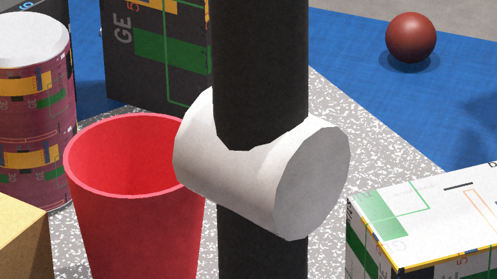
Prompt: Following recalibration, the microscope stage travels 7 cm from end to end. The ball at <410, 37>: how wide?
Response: About 4 cm.

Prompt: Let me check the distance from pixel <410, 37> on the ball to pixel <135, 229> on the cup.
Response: About 35 cm.

